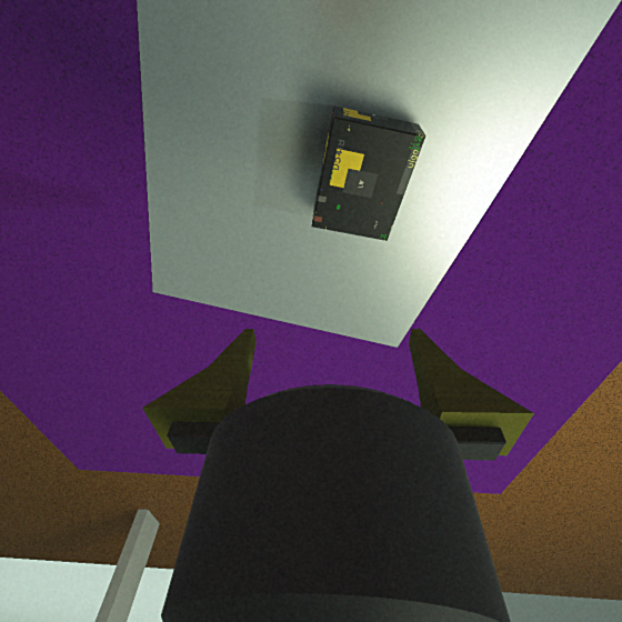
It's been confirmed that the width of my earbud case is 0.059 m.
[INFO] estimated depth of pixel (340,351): 0.32 m
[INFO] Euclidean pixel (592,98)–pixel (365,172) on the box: 0.12 m
